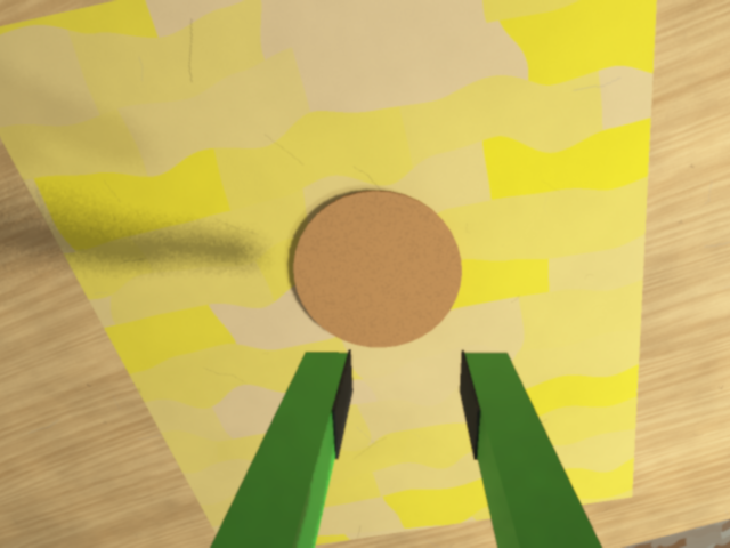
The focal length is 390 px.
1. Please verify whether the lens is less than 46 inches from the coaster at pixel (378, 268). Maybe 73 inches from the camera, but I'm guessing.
Yes.
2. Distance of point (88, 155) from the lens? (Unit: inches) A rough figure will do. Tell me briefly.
Approximately 8 inches.
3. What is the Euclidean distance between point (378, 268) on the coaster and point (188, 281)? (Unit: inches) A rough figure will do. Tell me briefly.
About 4 inches, straight-line.
